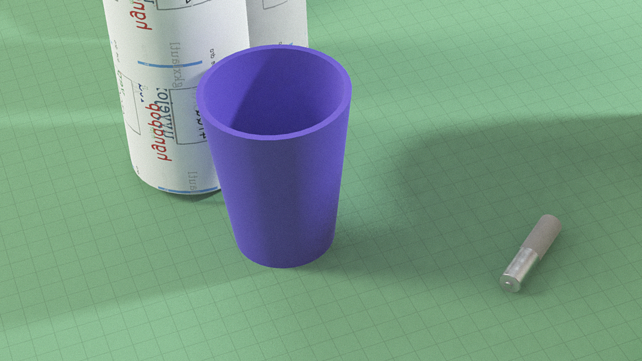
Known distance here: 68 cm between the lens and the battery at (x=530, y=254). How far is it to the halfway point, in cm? Going by the figure you gave, it's 34 cm.
